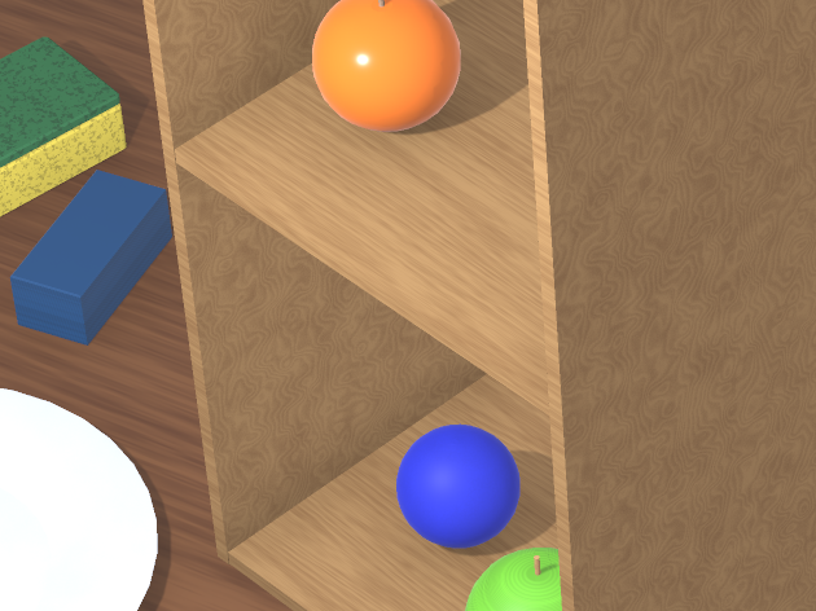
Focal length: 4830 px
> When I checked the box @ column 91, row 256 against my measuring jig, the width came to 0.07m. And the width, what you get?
0.07m.
